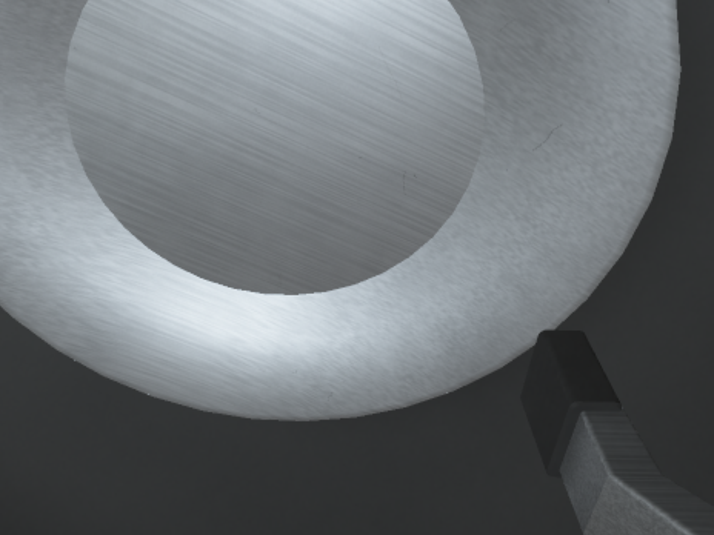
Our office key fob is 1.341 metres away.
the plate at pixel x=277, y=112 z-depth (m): 0.218
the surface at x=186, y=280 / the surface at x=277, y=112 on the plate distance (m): 0.081
